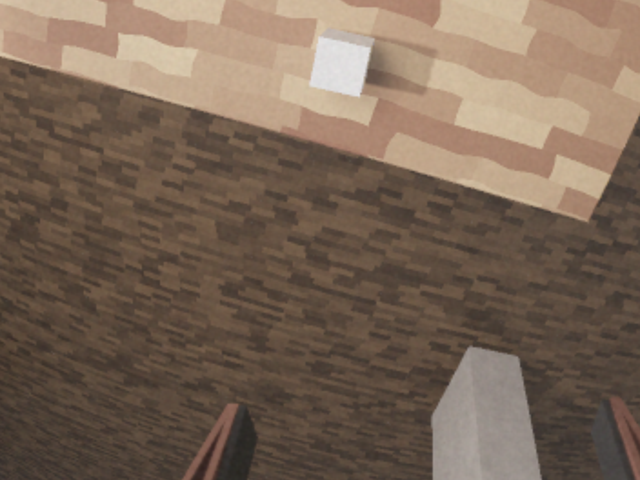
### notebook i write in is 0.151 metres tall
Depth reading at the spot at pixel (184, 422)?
about 1.96 metres

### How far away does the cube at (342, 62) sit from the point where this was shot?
about 0.324 metres

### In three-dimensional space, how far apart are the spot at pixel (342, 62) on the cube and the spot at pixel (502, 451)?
about 1.174 metres

